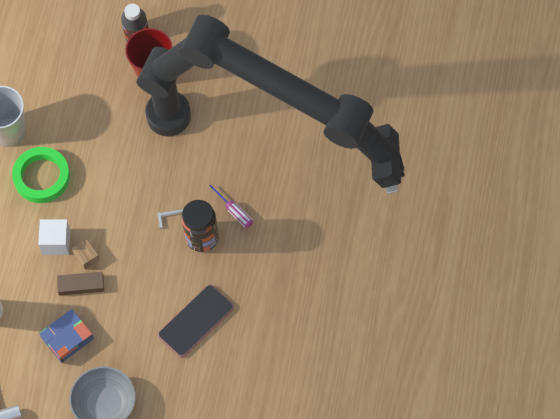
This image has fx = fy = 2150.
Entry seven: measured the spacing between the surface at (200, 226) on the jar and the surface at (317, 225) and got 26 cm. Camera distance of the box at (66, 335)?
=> 418 cm.
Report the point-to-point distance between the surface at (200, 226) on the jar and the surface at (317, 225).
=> 26 cm.
